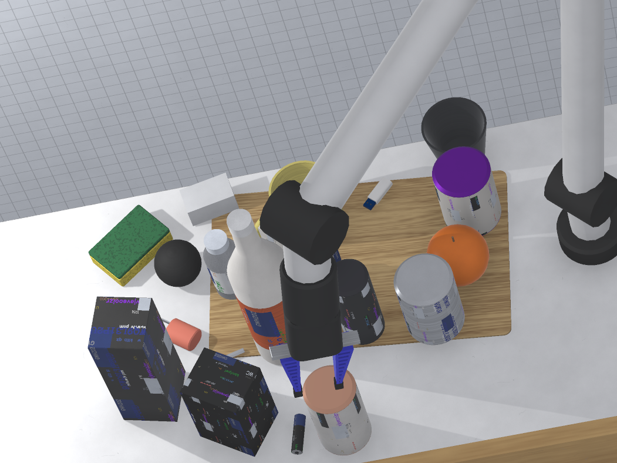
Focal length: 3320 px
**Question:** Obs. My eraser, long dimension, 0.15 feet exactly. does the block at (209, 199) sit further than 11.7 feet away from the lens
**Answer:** Yep.

